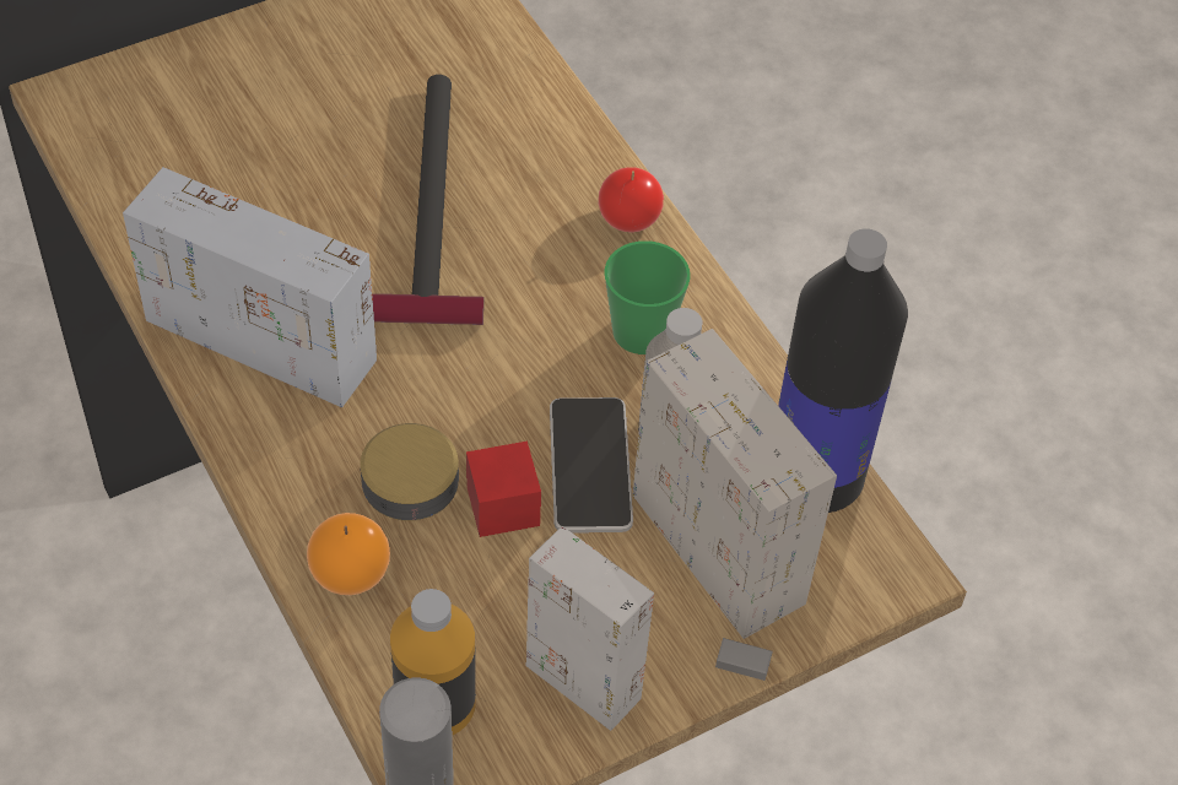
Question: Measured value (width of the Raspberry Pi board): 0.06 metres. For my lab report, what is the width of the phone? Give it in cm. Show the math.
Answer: Depth: about 179.4 cm
Edge pixels: (553, 466), (629, 463)
Span in pixels = sqrt((629 - 553)^2 + (466 - 463)^2) = 76 px
Focal length: about 2030 px
Physical span = depth * span in pixels / focal length = 179.4 * 76 / 2030 = 6.7 cm
